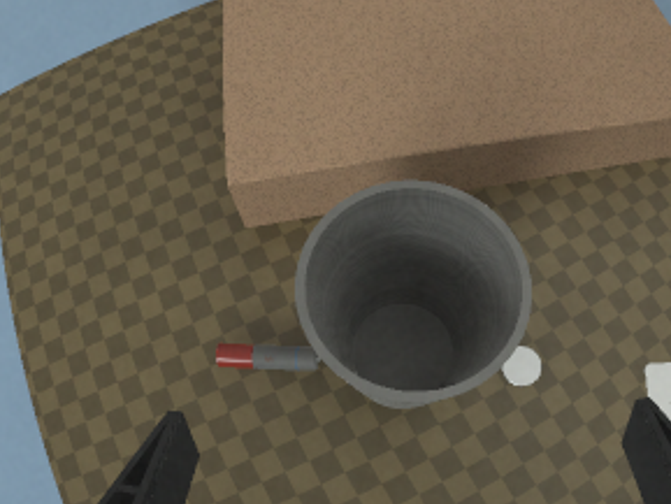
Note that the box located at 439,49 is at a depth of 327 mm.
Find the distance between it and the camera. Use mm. 327
